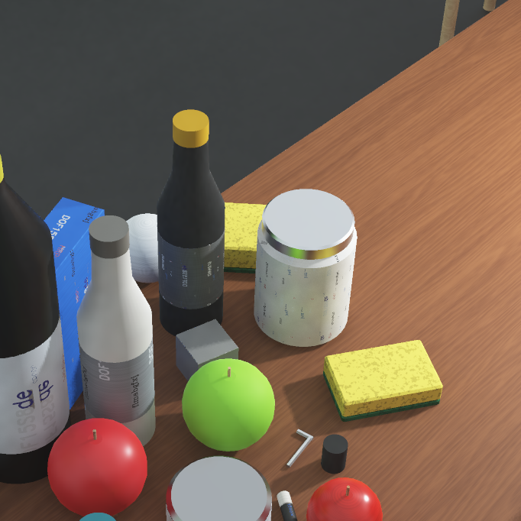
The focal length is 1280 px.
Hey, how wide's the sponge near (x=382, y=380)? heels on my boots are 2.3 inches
2.5 inches.
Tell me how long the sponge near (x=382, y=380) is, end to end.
3.8 inches.
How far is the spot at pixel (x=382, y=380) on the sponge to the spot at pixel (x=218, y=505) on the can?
8 inches.
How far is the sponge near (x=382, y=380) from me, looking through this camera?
44.5 inches.
